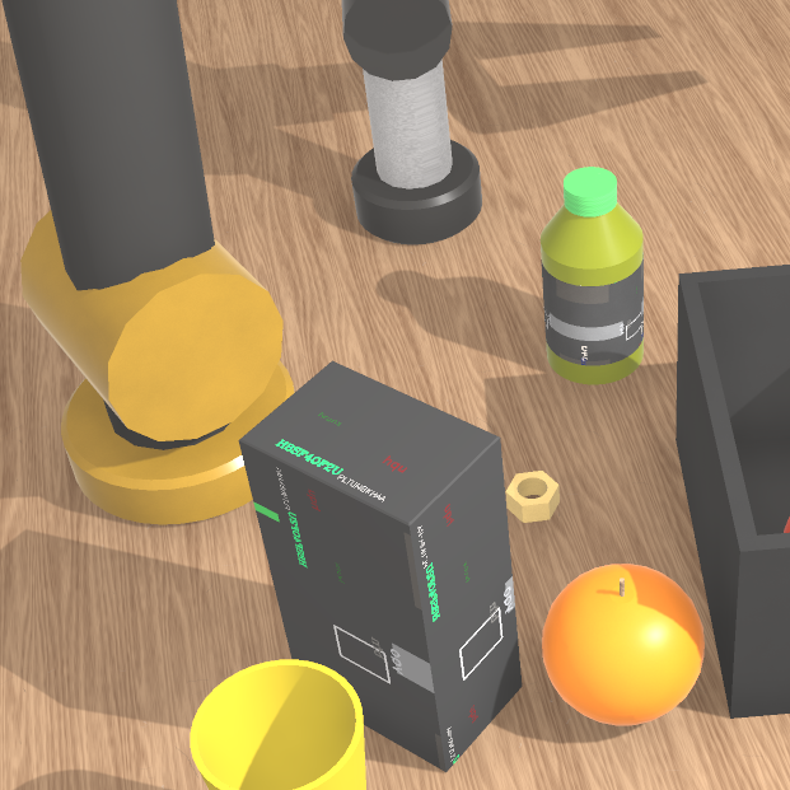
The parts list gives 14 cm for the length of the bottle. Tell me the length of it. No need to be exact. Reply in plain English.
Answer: It's 14 cm long.
